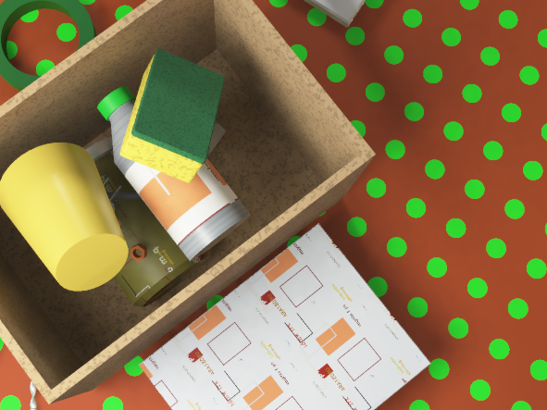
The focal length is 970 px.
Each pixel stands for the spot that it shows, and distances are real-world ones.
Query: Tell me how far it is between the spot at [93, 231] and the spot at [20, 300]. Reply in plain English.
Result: Looks like 17 cm.
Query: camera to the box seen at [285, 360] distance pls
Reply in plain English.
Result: It's about 86 cm away.
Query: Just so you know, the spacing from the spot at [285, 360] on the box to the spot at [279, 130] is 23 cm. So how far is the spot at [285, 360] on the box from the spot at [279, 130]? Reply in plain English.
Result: No need to estimate: it's 23 cm.
